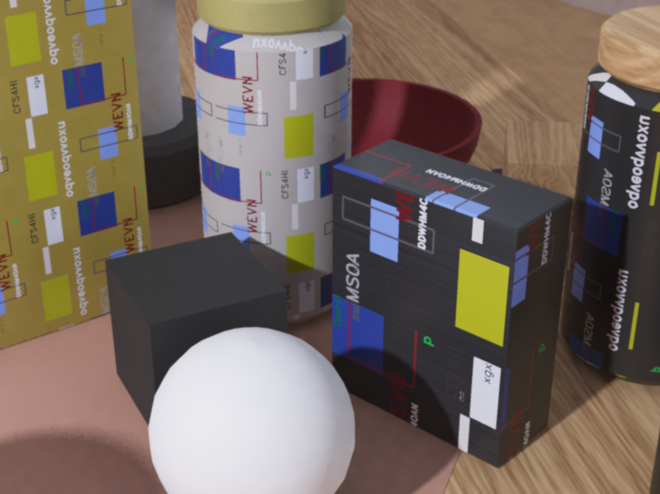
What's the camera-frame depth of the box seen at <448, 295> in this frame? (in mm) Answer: 392
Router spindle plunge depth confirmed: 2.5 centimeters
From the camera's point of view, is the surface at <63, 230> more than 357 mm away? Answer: Yes.
